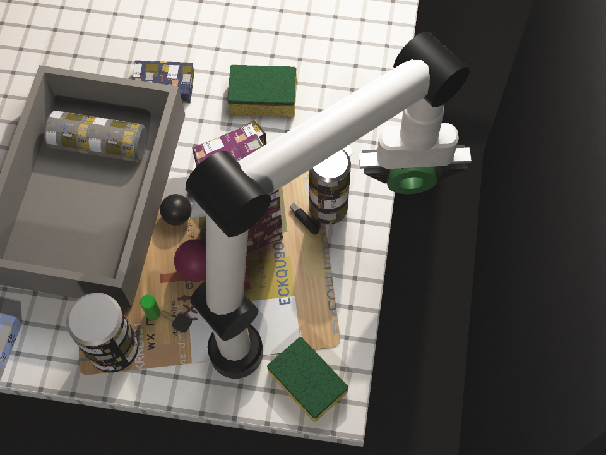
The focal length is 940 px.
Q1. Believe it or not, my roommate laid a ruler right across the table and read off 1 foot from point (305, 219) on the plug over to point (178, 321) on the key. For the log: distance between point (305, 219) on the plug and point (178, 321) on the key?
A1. 1 foot

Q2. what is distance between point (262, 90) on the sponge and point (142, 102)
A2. around 0.8 feet

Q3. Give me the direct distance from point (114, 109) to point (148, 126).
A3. around 0.3 feet

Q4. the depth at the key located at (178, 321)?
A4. around 5.6 feet

